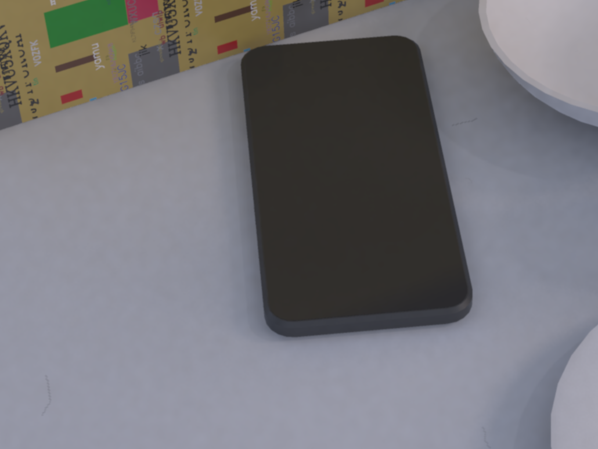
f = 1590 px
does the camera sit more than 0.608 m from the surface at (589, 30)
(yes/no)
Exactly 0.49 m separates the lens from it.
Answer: No
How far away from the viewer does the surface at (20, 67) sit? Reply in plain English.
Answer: The depth is 0.459 m.
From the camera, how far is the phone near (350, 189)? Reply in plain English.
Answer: 0.441 m.
